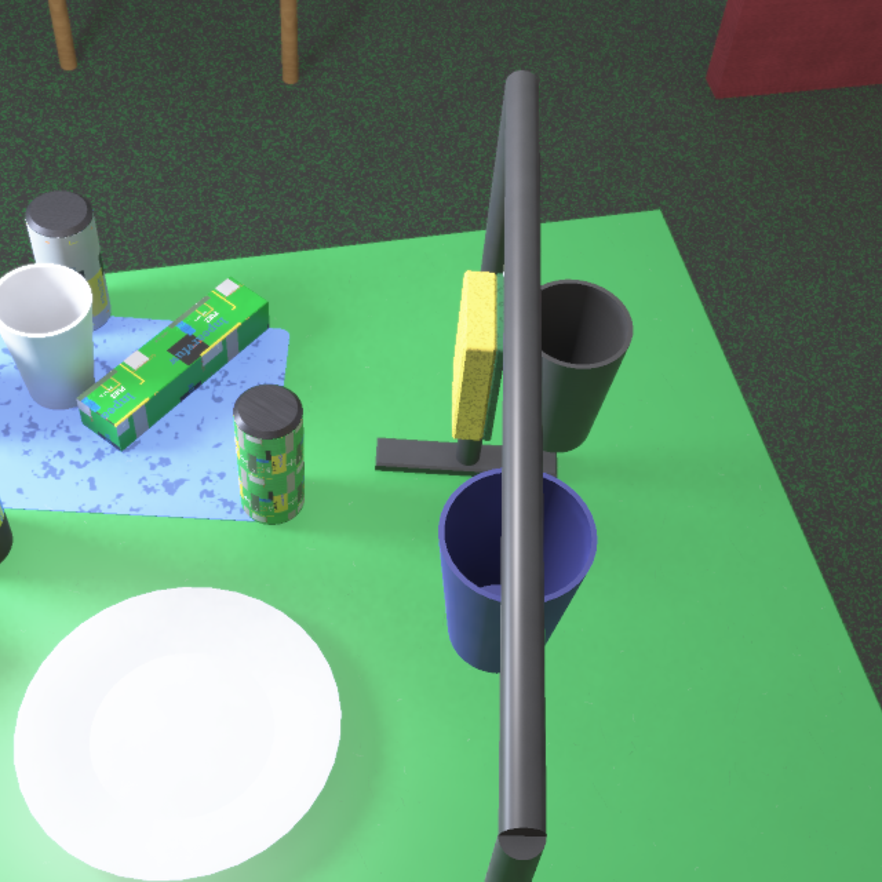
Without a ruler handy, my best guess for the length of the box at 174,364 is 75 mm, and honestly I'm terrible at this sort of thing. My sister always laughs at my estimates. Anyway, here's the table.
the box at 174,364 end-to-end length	189 mm
